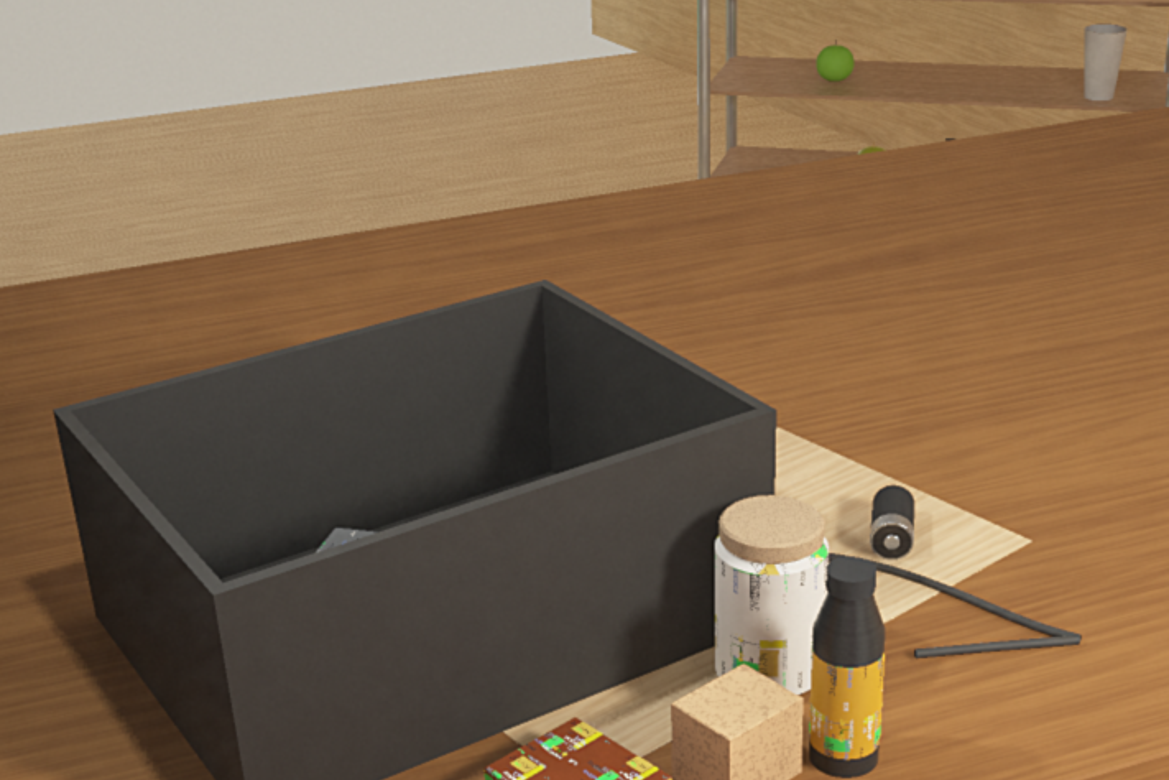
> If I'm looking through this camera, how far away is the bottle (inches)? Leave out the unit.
40.7
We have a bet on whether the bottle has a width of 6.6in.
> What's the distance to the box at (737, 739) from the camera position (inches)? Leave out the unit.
40.2
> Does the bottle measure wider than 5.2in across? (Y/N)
N
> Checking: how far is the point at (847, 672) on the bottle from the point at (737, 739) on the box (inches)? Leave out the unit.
3.1
